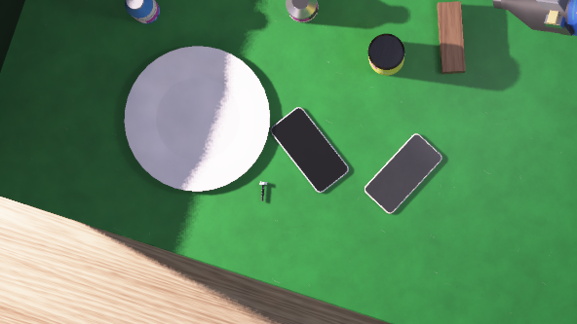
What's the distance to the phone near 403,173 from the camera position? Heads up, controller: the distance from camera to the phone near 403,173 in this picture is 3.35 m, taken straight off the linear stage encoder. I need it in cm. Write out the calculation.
Distance ≈ 335.0 cm (given)
No estimate is needed, so the answer is 335.0 cm.
